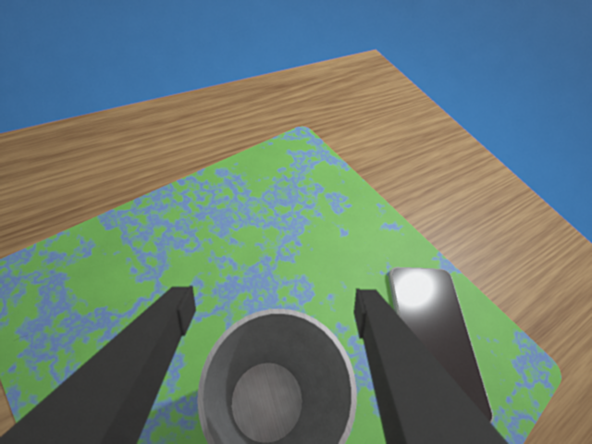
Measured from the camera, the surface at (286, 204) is 385 mm away.
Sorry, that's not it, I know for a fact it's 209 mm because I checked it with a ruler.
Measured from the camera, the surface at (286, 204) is 209 mm away.
